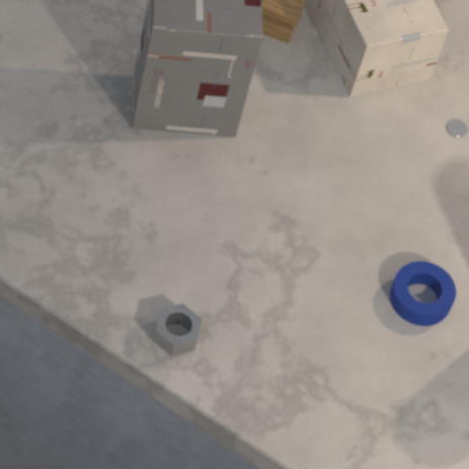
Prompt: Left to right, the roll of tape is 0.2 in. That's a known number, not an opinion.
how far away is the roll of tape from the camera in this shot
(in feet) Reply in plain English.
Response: Around 6.3 ft.

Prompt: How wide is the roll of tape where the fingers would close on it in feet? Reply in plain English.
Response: Roughly 0.2 ft. The 0.2 in figure must have the wrong number or unit.

